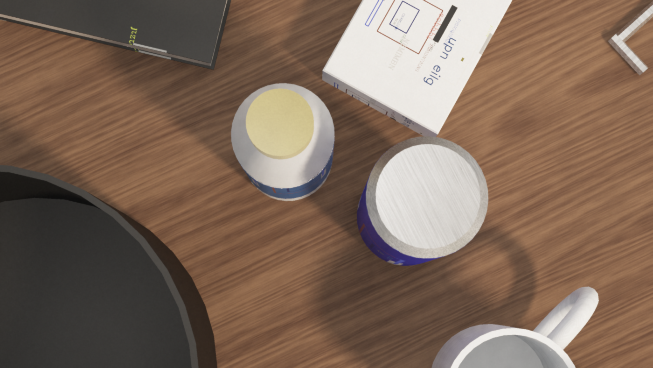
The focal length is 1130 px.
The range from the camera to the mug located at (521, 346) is 0.61 m.
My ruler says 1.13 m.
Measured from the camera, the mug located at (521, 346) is 1.13 m away.
